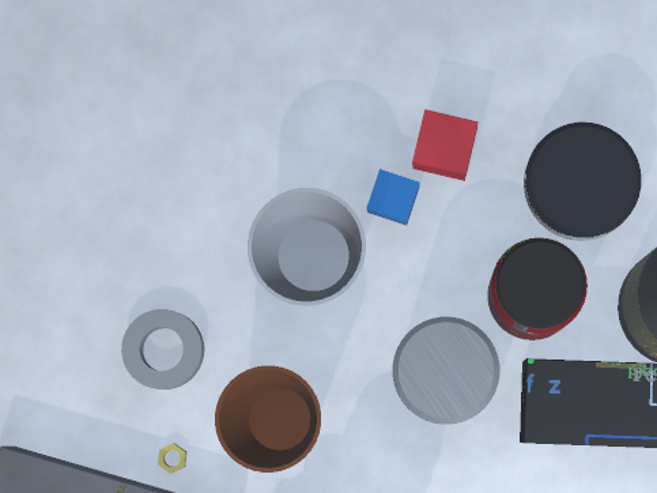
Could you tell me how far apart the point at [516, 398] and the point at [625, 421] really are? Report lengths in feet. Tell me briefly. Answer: About 0.4 ft apart.
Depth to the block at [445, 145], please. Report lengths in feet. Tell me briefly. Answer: The camera is 4.9 ft from the block at [445, 145].
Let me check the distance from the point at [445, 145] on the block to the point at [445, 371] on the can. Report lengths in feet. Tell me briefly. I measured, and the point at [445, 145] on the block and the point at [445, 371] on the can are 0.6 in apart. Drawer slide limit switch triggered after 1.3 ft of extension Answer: That 0.6 in doesn't fit this picture. I'd estimate 0.6 ft.
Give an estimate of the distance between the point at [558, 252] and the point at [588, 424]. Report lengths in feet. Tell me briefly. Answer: It's about 0.4 ft.
